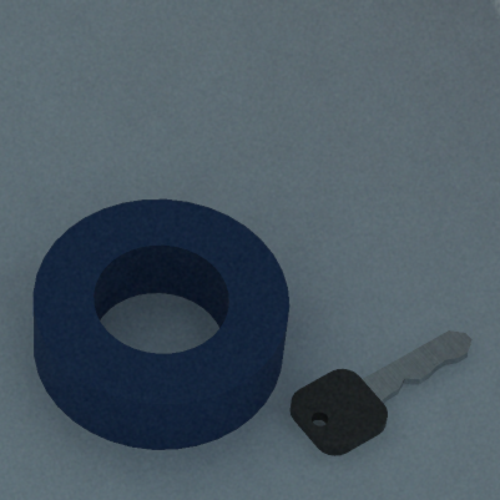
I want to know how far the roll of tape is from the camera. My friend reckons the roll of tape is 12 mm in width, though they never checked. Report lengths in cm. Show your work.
True size ≈ 5.9 cm
Opposite edges: (34, 324), (287, 324)
Size in pixels = 287 - 34 = 253 px
Focal length ≈ 2490 px
Distance = focal length * true size / size in pixels = 2490 * 5.9 / 253 = 58.1 cm
